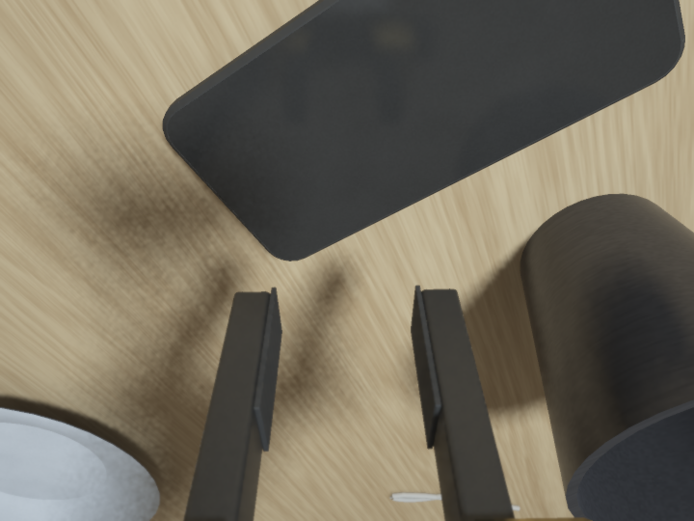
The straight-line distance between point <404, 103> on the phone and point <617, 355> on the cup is 0.093 m.
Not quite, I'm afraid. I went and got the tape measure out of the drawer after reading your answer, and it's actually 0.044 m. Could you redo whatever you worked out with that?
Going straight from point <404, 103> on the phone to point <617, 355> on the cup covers 0.044 m.
